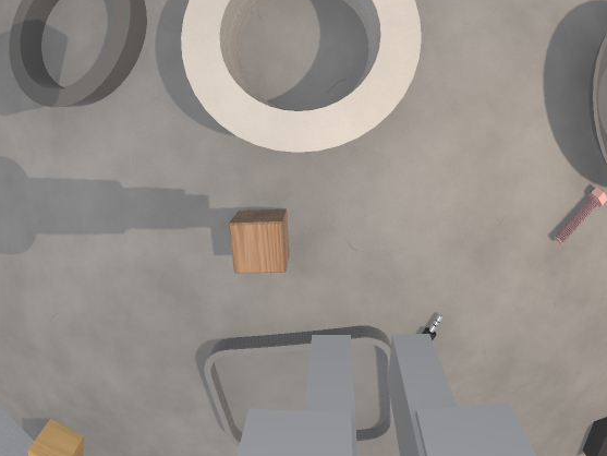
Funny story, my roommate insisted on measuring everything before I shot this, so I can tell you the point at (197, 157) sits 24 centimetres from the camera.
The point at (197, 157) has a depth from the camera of 24 centimetres.
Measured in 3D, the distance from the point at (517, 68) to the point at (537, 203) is 9.4 centimetres.
